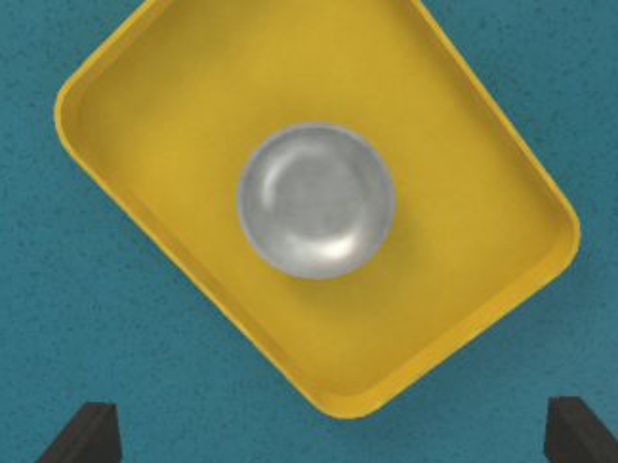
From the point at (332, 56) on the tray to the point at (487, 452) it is 28 centimetres.
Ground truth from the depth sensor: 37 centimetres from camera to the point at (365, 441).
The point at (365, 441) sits 37 centimetres from the camera.
